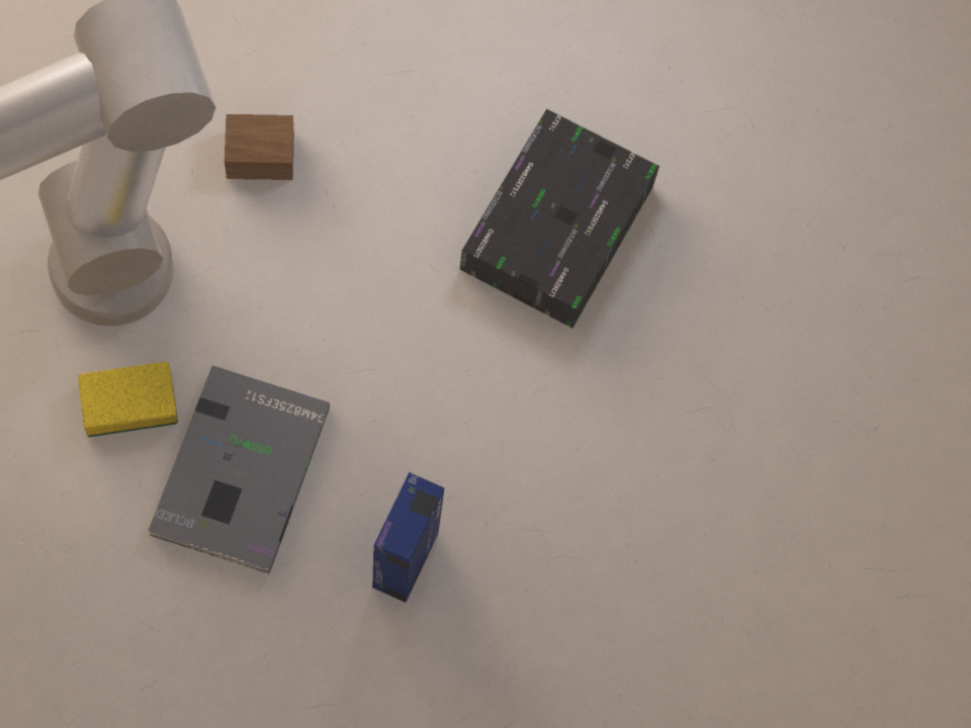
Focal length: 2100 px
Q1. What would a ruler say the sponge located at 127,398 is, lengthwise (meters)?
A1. 0.1 m.

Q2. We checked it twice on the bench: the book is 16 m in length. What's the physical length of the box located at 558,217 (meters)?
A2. 0.2 m.

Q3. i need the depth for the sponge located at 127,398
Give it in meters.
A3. 2.4 m.

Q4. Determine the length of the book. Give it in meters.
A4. Roughly 0.2 m. The 16 m figure must have the wrong number or unit.

